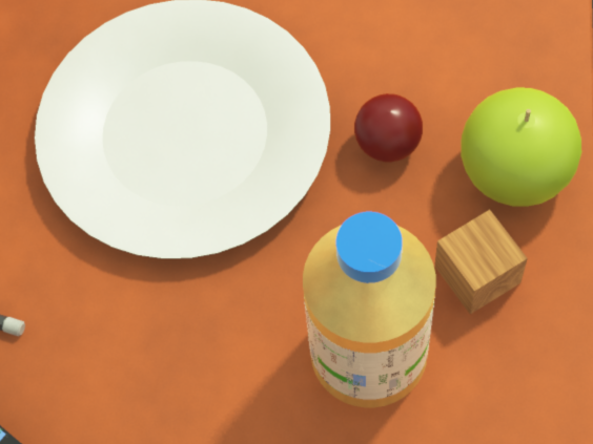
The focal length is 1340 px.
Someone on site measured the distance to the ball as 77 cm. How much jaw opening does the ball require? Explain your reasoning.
Distance = 77.0 cm (from the question)
Endpoints: (354, 127), (422, 127)
Size in pixels = 422 − 354 = 68 px
Physical size = distance × size in pixels / focal length = 77.0 × 68 / 1340 = 3.9 cm
